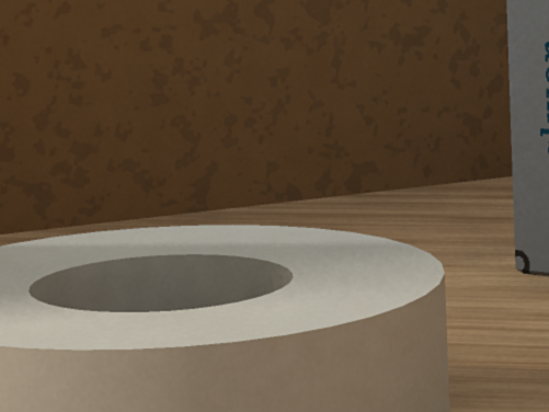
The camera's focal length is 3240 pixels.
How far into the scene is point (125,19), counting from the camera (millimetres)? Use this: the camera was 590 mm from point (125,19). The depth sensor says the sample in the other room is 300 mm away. 590 mm
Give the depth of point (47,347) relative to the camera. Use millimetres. 406 mm
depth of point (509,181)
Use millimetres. 616 mm
